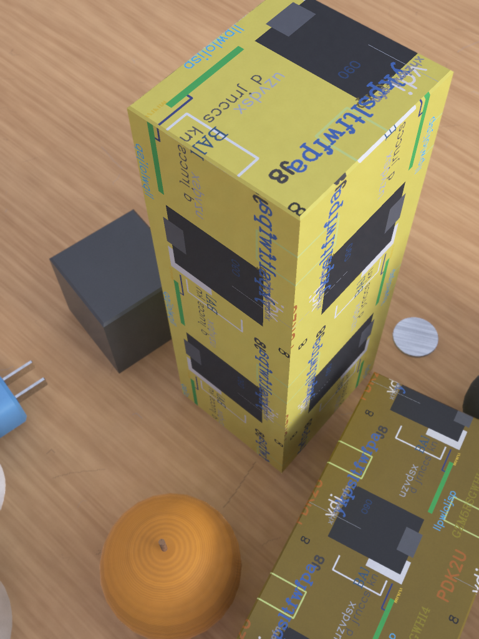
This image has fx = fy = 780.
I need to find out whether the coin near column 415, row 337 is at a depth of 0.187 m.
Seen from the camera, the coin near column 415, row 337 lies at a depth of 0.423 m.
